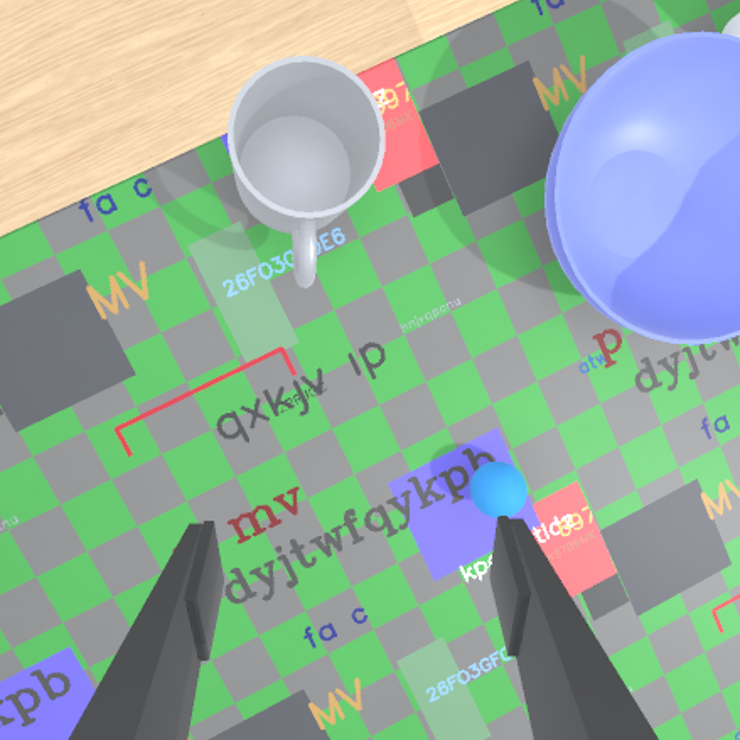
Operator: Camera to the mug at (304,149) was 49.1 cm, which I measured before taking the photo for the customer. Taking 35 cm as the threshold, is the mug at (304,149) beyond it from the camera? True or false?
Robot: true
